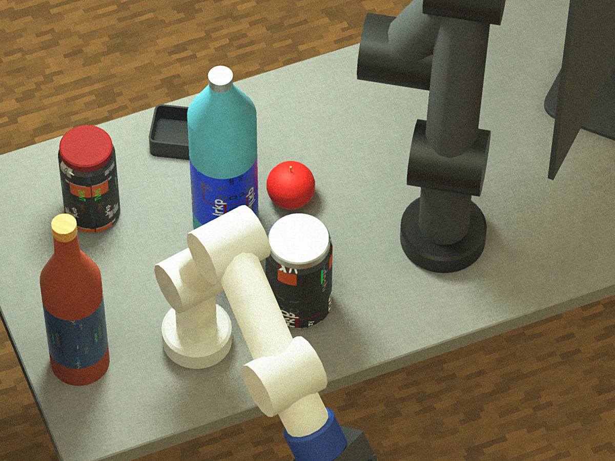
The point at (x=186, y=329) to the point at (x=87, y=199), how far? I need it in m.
roughly 0.24 meters
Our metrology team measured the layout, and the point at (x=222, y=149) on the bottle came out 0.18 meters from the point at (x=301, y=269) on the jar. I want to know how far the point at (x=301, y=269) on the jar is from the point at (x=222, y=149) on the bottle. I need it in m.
0.18 meters
